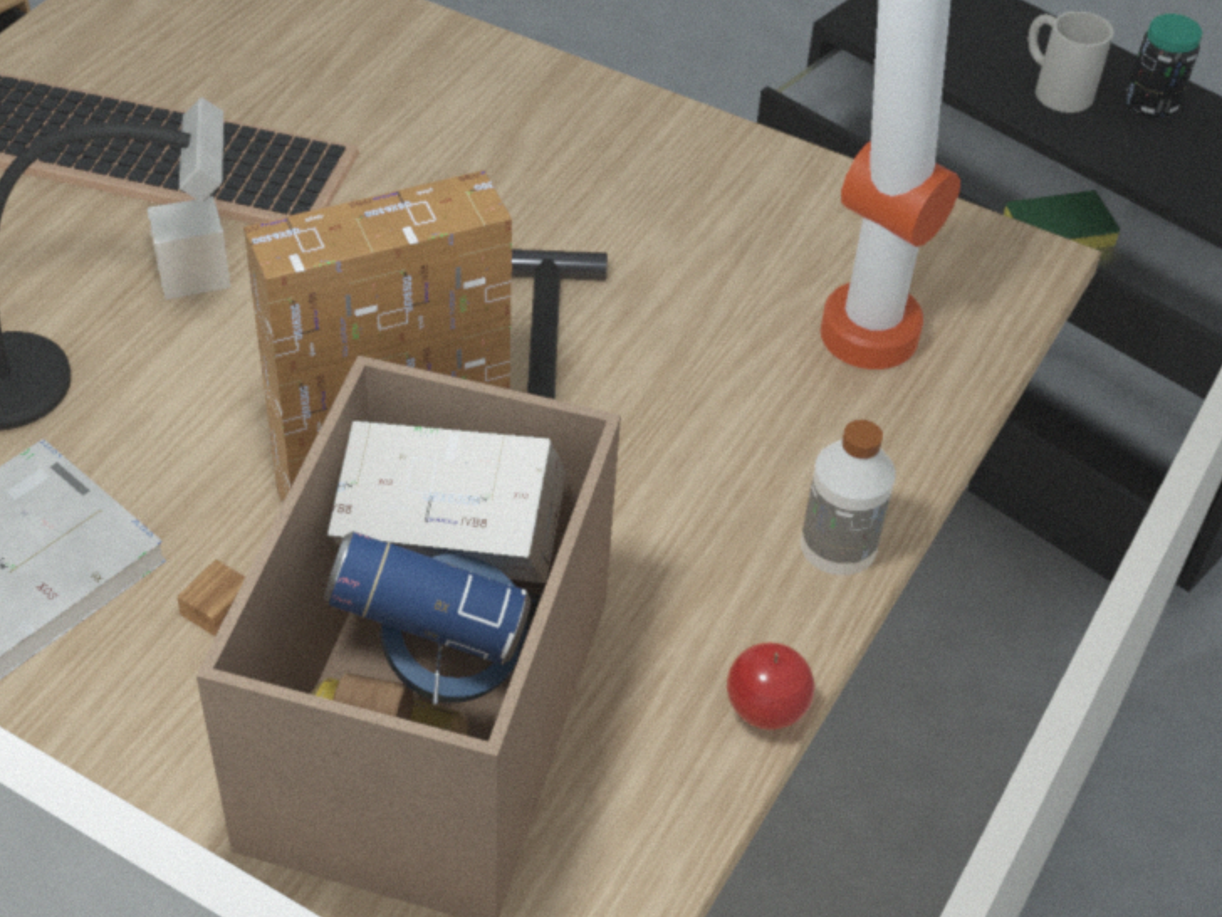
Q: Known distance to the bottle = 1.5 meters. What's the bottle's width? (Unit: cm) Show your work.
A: Distance ≈ 150.0 cm (from the question)
Edge pixels: (811, 487), (886, 506)
Apparent size = √((886 − 811)² + (506 − 487)²) = 77 px
Focal length ≈ 1860 px
Actual size = distance × apparent size / focal length = 150.0 × 77 / 1860 = 6.2 cm
